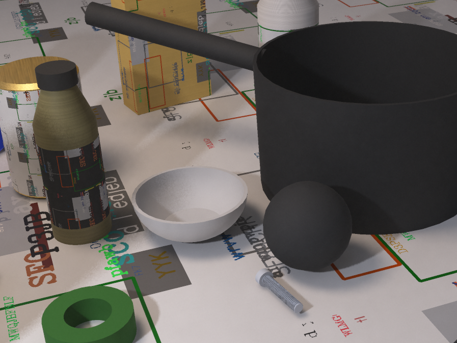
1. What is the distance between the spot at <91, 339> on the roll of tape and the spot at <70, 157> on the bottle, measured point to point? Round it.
6 inches
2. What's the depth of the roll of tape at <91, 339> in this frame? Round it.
20 inches
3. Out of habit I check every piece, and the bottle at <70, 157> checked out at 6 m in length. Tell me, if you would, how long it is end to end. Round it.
I think there's been a mix-up: it looks like 6 inches, not 6 m.
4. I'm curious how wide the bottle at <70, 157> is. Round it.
2 inches
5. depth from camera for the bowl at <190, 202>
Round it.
27 inches
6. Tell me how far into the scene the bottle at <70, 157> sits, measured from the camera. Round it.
24 inches
